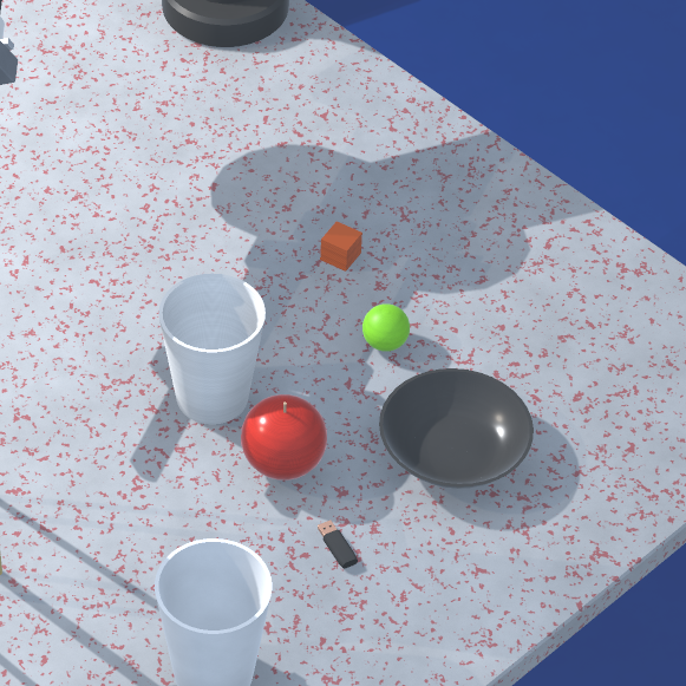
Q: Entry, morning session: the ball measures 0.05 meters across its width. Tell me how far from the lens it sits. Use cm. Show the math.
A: Physical span ~ 5.0 cm (given)
Endpoints: (363, 327), (409, 327)
Apparent span = 409 - 363 = 46 px
Focal length ~ 2470 px
Distance from the camera = focal length * physical span / apparent span = 2470 * 5.0 / 46 = 268.5 cm
